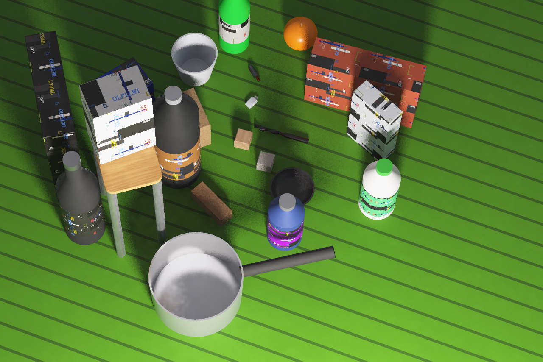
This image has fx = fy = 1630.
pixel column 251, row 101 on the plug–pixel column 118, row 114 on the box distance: 1.9 feet
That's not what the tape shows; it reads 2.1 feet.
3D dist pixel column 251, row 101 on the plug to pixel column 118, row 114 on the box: 2.1 feet
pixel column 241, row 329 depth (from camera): 10.8 feet
